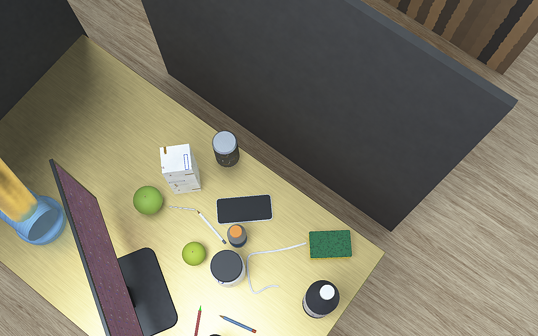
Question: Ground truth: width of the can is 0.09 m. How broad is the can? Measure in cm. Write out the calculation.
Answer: Actual span = 9.0 cm (from the question)
So the width is 9.0 cm.
